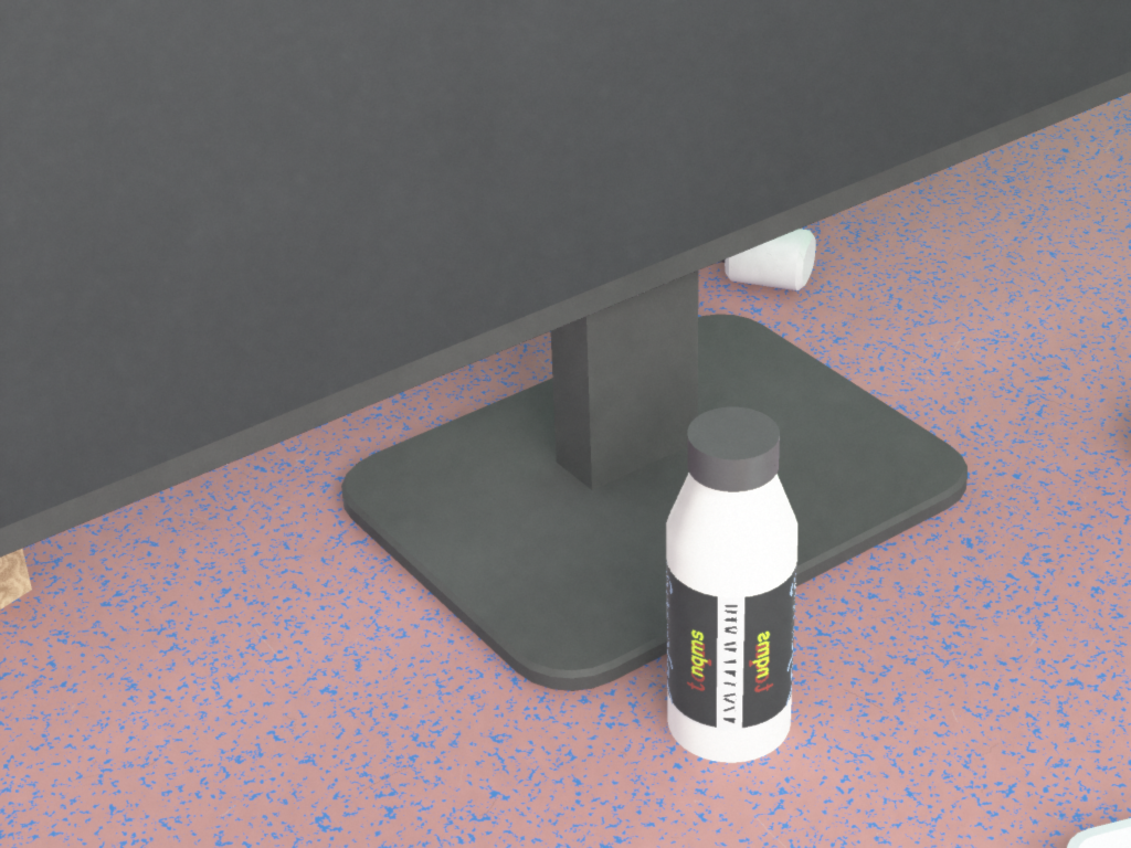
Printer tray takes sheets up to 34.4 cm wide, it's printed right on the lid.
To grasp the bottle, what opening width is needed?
4.3 cm
